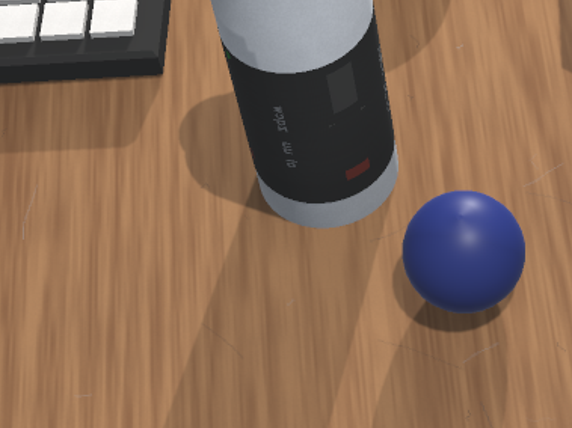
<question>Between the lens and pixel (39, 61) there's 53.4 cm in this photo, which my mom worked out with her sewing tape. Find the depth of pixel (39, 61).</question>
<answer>53.4 cm.</answer>
